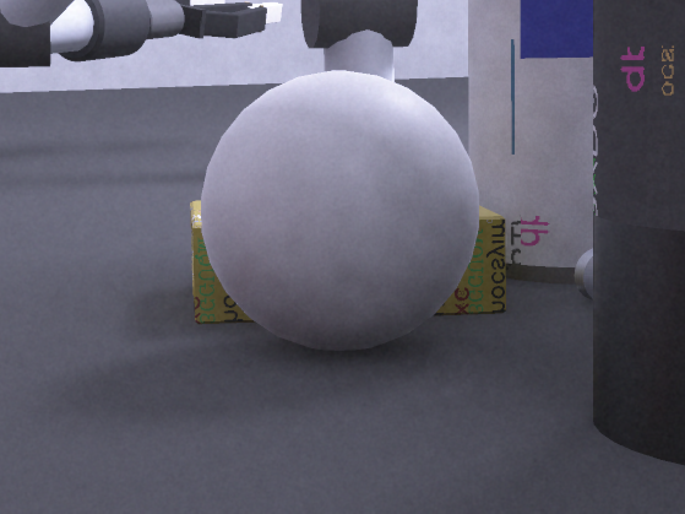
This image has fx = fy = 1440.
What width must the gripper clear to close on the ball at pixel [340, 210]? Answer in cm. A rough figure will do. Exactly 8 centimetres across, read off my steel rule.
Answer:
8 centimetres.
